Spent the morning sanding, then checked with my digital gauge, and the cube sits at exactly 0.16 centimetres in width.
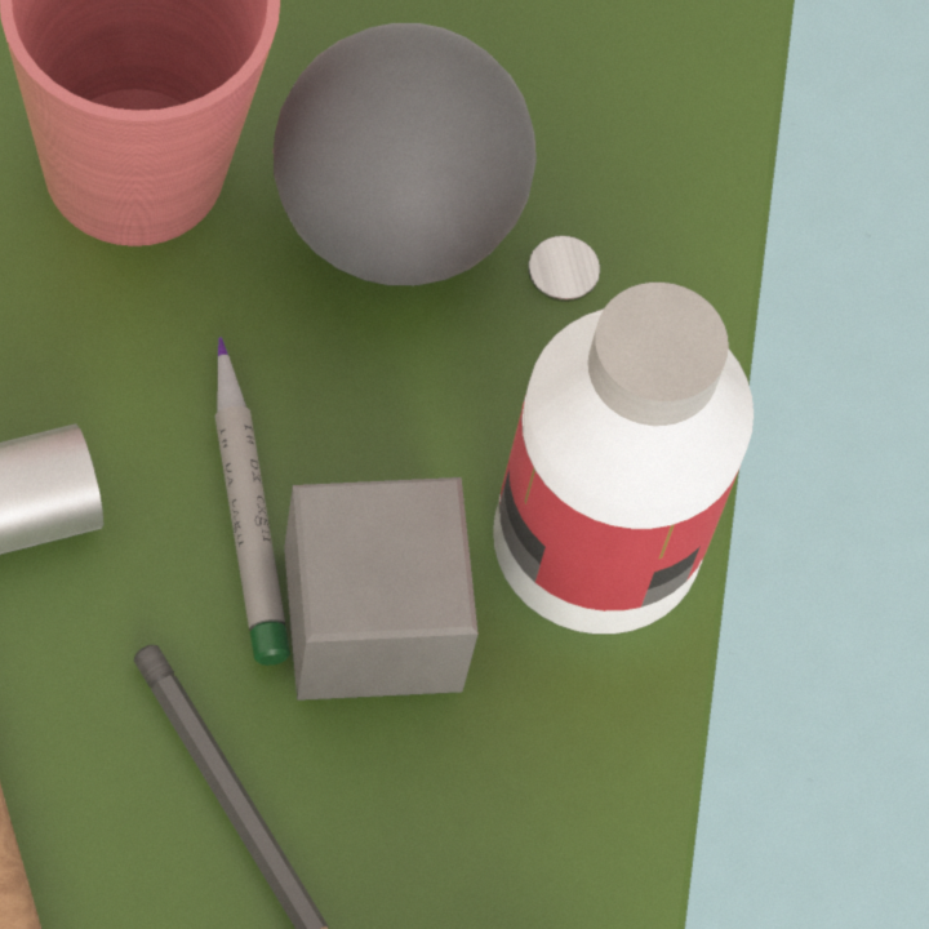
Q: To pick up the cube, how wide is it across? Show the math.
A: 0.16 centimetres can't be right, so I'll go by the picture.
Distance from the camera ≈ 88.4 cm
Edges: (287, 593), (470, 583)
Apparent span = √((470 − 287)² + (593 − 583)²) = 183 px
Focal length ≈ 3680 px
Physical span = distance from the camera × apparent span ÷ focal length = 88.4 × 183 ÷ 3680 = 4.4 cm
